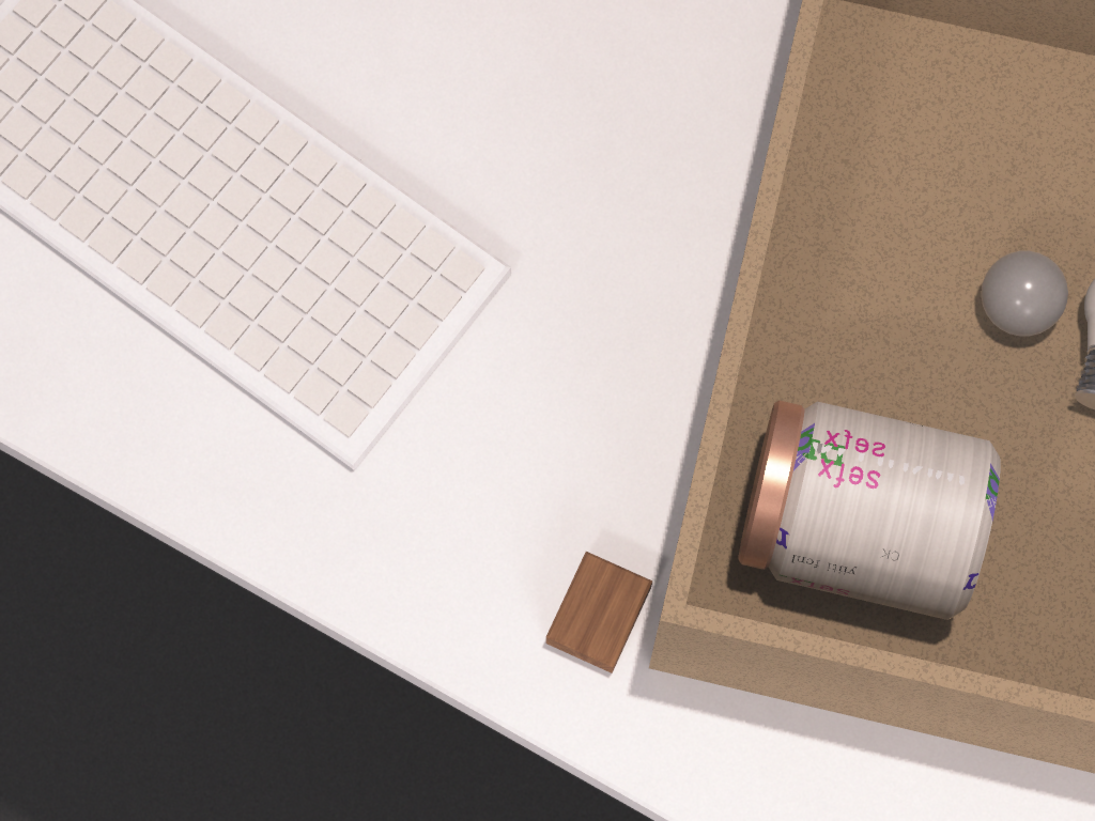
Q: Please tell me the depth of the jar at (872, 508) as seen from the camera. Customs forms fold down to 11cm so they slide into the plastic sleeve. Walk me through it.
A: Physical size ≈ 11.1 cm
Edge pixels: (754, 480), (988, 535)
Size in pixels = √((988 - 754)² + (535 - 480)²) = 240 px
Focal length ≈ 2580 px
Depth = focal length · physical size / size in pixels = 2580 · 11.1 / 240 = 119.3 cm
